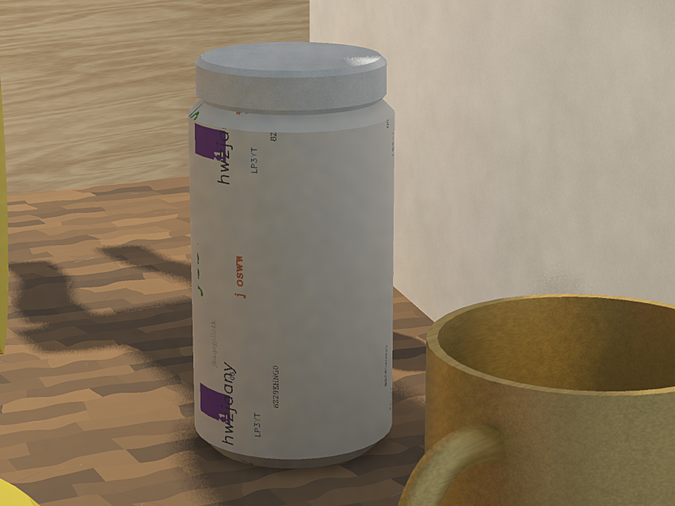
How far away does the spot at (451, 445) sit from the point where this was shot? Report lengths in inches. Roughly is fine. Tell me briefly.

17 inches, roughly.

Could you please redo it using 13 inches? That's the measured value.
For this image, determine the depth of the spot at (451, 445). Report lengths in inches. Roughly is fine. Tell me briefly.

13 inches from the camera.

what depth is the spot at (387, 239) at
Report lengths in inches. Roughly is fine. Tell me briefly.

Depth: 18 inches.

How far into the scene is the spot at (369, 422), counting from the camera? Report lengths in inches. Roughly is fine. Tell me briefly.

19 inches.

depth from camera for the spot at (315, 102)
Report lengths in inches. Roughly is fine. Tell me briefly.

It's 17 inches away.

